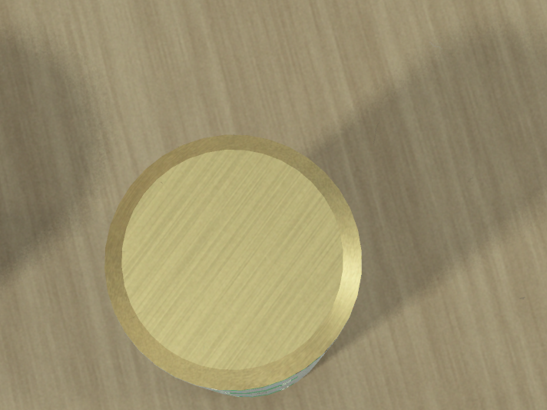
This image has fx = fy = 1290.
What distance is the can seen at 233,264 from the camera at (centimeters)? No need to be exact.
around 26 centimeters
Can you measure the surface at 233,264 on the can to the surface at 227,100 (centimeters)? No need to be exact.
around 15 centimeters
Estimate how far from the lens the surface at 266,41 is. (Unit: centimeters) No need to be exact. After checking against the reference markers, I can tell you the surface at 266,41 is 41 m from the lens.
41 m can't be right. It looks like about 41 centimeters.
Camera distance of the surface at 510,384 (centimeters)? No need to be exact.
around 39 centimeters
